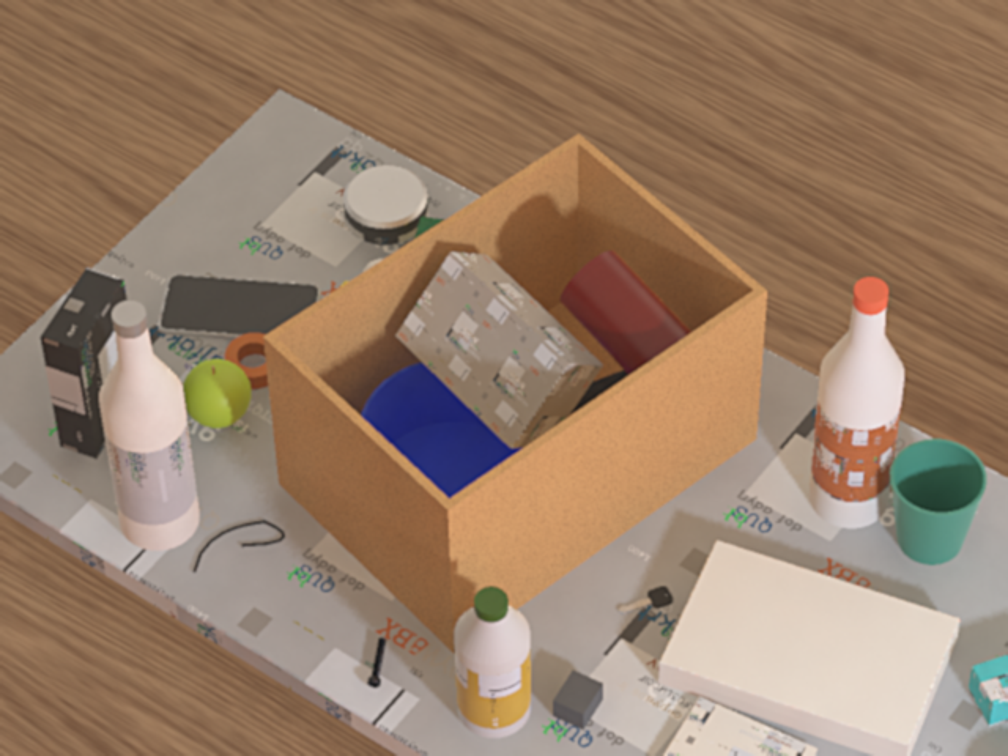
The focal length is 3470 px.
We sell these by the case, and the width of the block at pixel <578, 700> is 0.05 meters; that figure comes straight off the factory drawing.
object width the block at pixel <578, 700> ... 0.05 meters
